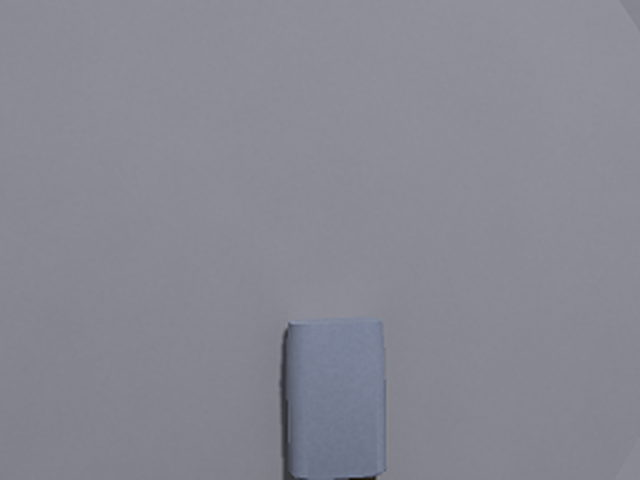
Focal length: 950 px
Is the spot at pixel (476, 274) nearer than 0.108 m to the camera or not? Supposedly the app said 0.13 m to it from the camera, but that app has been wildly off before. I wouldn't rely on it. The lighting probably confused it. No.
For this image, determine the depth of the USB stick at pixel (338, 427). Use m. Roughly 0.147 m from the viewpoint.
